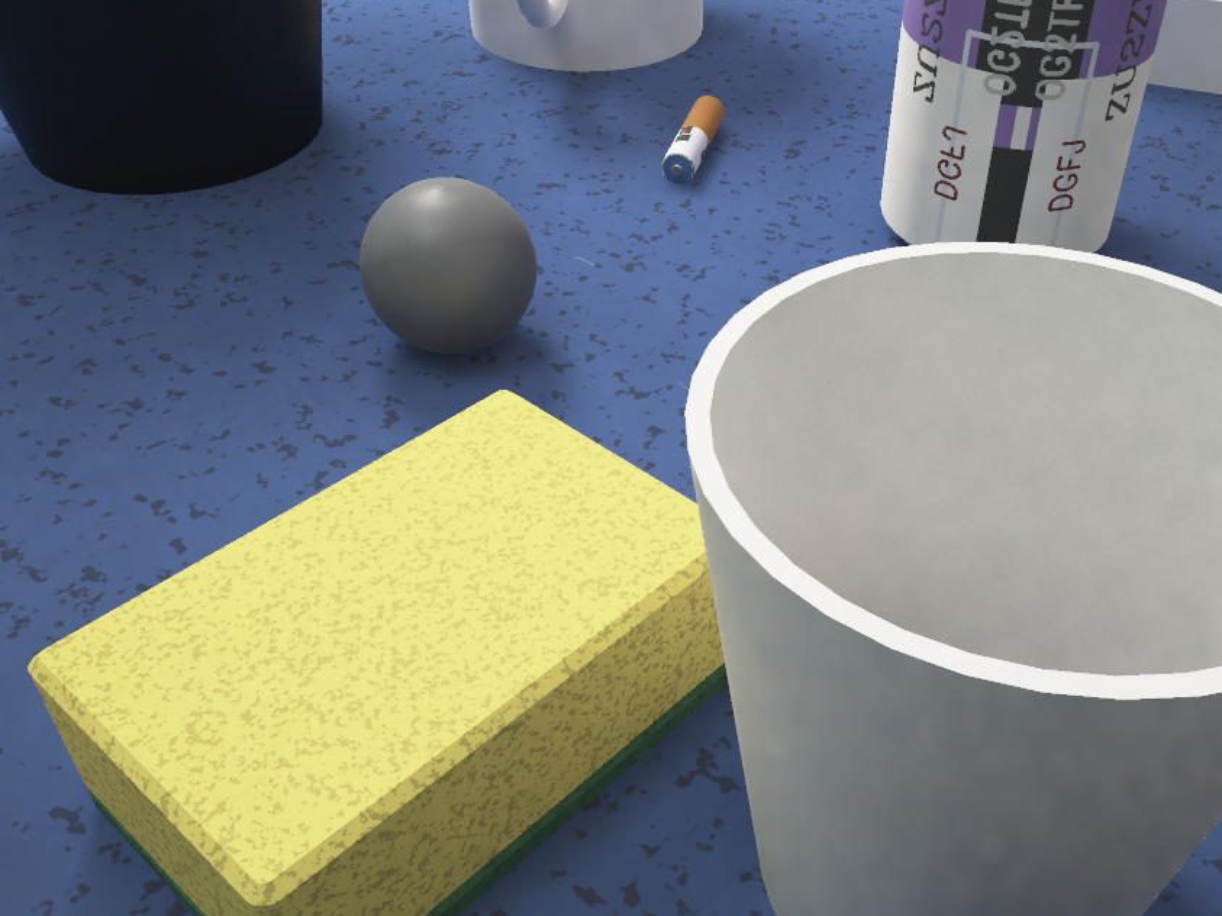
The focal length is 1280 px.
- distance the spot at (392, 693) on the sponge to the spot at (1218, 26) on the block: 39 centimetres
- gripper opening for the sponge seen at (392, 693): 7 centimetres
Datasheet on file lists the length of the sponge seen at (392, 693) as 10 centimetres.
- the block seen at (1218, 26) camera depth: 44 centimetres
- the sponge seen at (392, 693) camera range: 19 centimetres
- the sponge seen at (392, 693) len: 10 centimetres
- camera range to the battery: 39 centimetres
